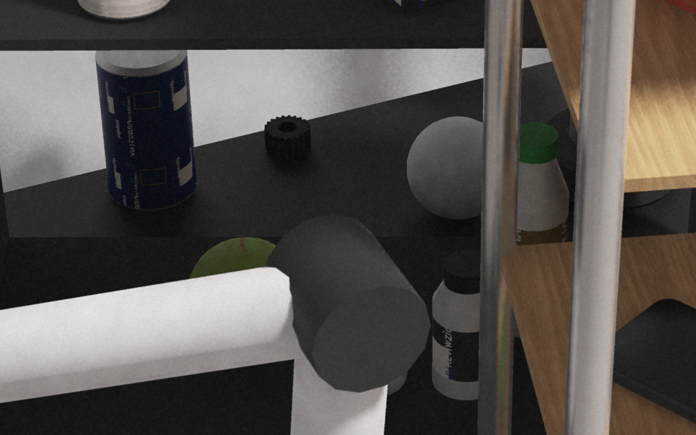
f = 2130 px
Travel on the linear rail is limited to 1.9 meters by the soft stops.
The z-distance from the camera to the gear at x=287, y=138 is 1.619 meters.
